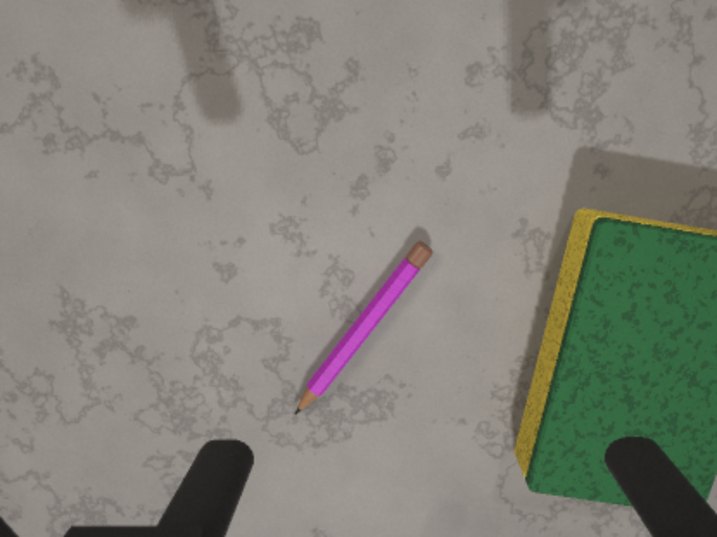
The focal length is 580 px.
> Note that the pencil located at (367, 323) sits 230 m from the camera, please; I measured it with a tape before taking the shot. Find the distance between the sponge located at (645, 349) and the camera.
About 206 millimeters
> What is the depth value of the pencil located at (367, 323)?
About 227 millimeters, going by the photo. Is 230 m a typo?
